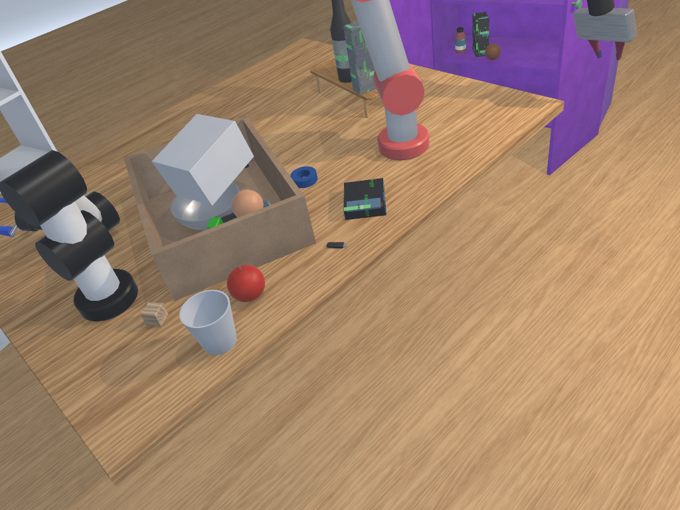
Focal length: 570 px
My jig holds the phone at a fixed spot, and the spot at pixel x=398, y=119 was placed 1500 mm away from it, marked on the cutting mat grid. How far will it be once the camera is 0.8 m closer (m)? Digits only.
0.7
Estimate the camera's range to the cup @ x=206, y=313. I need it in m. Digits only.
1.158
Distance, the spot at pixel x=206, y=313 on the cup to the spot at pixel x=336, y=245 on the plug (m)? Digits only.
0.341
